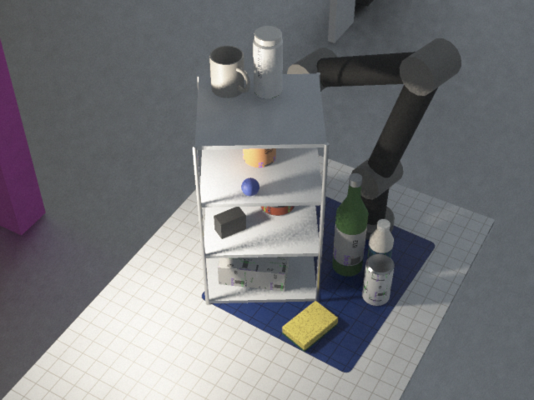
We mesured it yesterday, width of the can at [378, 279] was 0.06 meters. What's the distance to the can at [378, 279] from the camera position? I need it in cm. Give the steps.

Actual size ≈ 6.0 cm (your figure)
Edges: (364, 278), (392, 281)
Size in pixels = √((392 − 364)² + (281 − 278)²) = 28 px
Focal length ≈ 840 px
Depth = focal length × actual size ÷ size in pixels = 840 × 6.0 ÷ 28 = 180.0 cm
